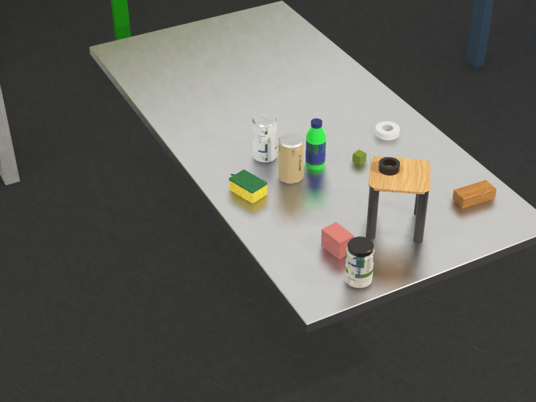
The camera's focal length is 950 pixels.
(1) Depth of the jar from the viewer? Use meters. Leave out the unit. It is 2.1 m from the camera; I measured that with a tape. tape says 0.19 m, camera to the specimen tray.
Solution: 2.1
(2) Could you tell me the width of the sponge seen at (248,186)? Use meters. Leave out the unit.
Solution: 0.06
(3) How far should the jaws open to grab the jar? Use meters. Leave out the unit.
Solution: 0.06
